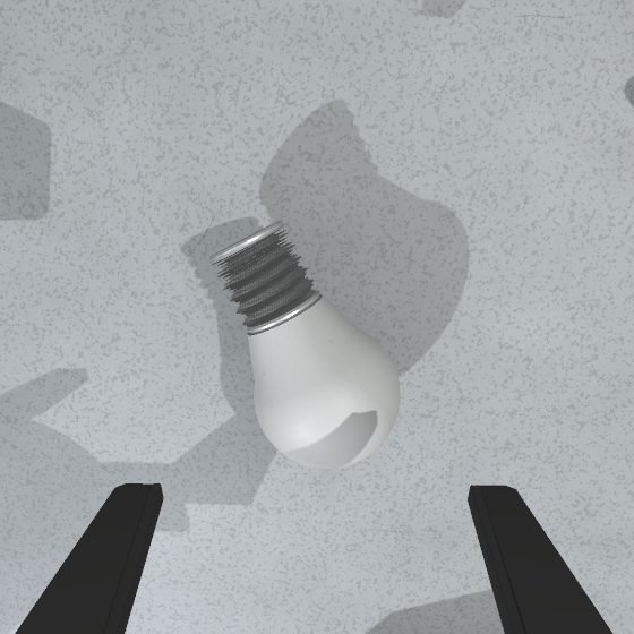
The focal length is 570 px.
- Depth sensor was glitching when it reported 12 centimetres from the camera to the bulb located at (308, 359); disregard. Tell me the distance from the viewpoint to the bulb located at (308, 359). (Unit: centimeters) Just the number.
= 16.2
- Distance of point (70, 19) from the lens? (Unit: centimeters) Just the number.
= 18.1
